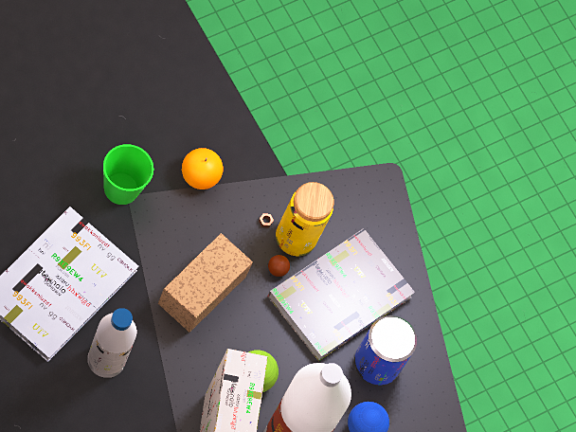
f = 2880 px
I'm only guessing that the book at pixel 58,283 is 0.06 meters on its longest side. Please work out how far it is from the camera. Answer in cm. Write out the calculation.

Physical size ≈ 20.8 cm
Endpoints: (12, 330), (104, 236)
Apparent size = √((104 - 12)² + (330 - 236)²) = 132 px
Depth = focal length × physical size / apparent size = 2880 × 20.8 / 132 = 453.8 cm
